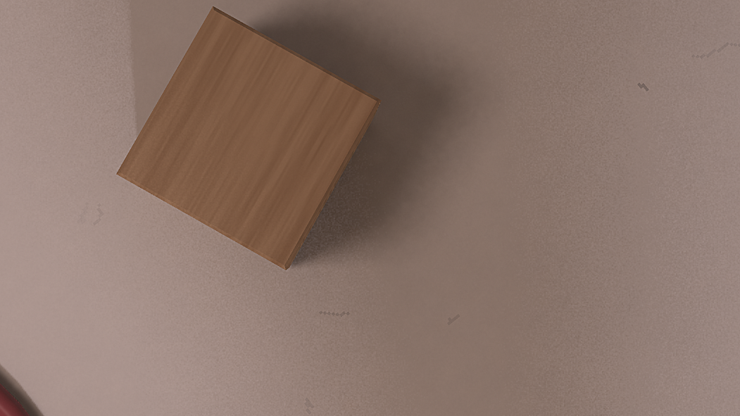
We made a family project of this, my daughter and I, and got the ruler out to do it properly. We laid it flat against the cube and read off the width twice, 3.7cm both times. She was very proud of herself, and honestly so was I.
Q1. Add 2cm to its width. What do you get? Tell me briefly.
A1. That comes to 5.7cm.

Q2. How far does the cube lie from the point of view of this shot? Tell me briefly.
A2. The distance between the lens and the cube is 26.1cm.

